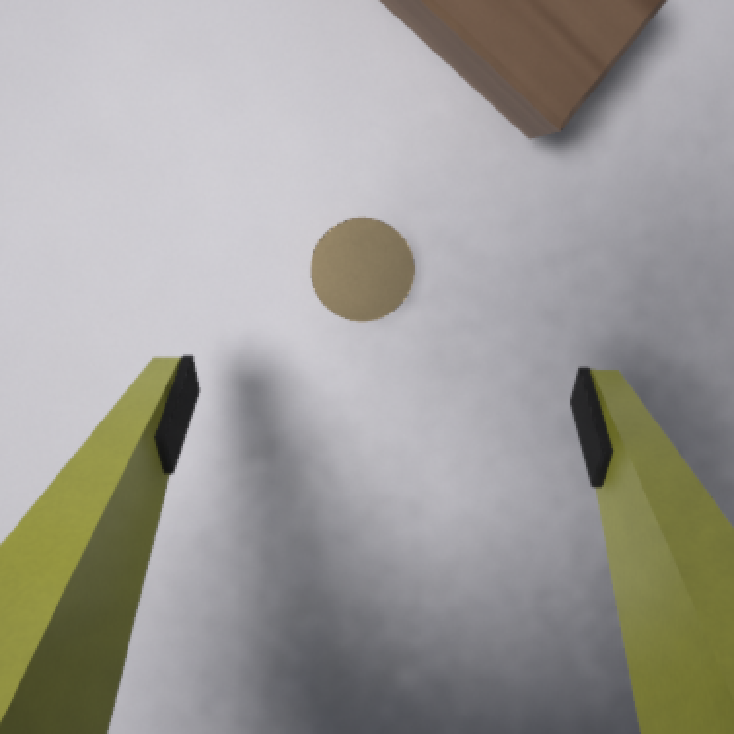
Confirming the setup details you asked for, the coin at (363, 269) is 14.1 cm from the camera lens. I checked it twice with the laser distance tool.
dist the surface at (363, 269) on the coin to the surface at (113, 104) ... 5.4 cm
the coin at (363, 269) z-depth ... 14.1 cm
